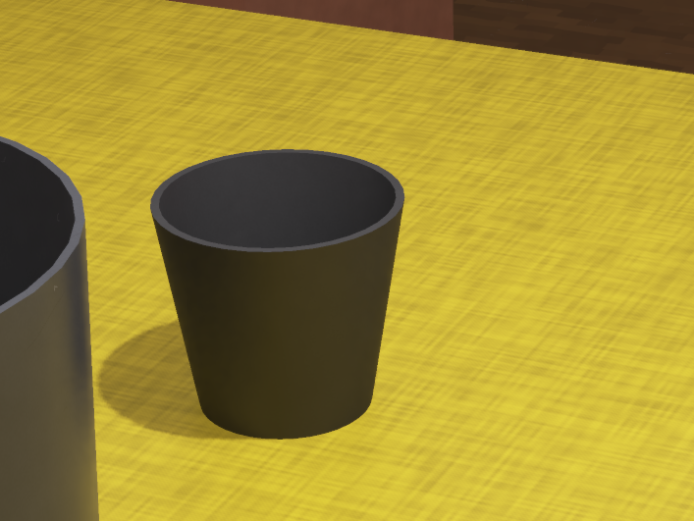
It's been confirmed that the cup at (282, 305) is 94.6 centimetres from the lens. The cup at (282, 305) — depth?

94.6 centimetres.

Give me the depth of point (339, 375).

97 centimetres.

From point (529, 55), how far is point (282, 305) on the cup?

38.8 centimetres.

